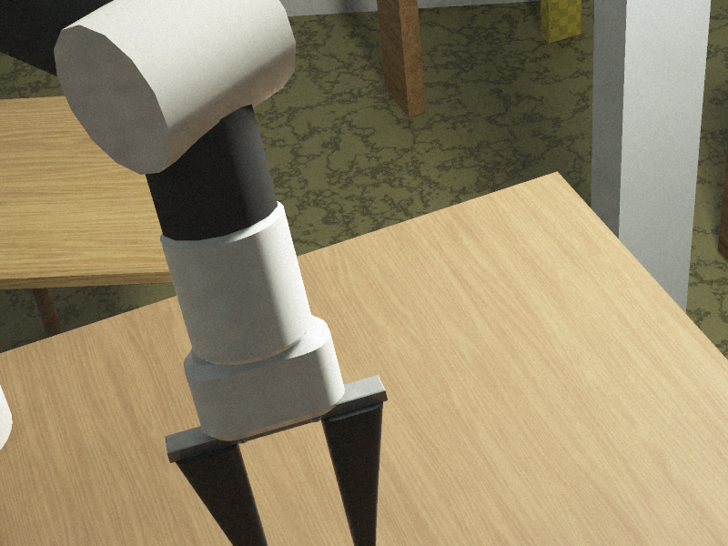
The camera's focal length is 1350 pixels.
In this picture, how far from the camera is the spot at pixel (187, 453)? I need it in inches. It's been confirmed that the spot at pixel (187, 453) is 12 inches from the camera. 12 inches
